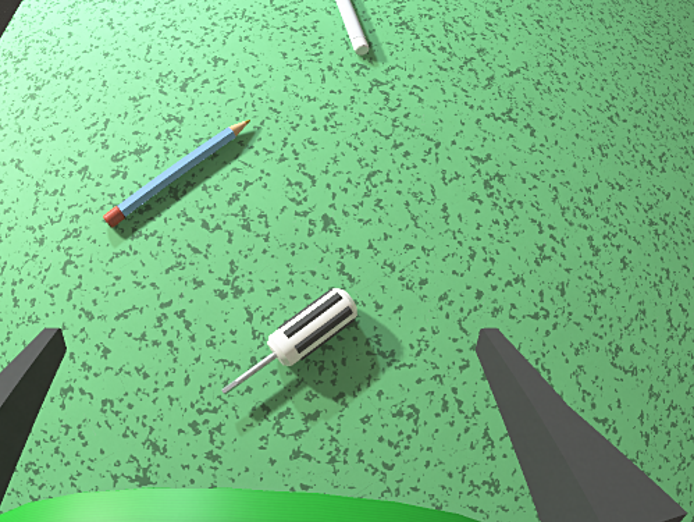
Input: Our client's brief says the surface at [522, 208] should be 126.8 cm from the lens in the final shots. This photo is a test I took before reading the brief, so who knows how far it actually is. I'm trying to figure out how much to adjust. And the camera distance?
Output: roughly 34.5 cm
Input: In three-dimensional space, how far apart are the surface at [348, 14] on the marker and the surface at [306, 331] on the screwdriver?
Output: roughly 27.2 cm
